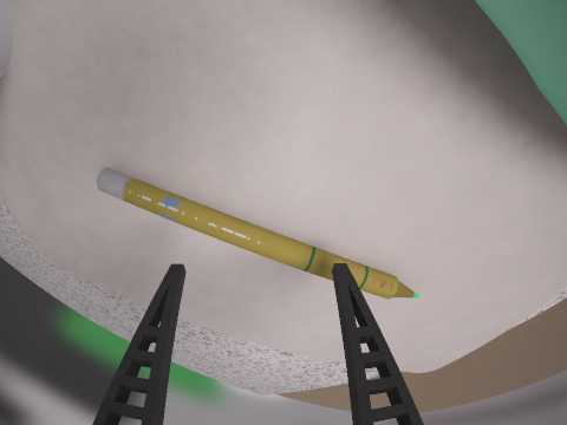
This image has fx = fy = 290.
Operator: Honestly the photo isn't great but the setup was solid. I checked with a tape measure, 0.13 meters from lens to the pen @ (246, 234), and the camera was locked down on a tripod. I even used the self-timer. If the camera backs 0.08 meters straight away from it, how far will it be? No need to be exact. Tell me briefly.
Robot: That comes to 0.21 meters.
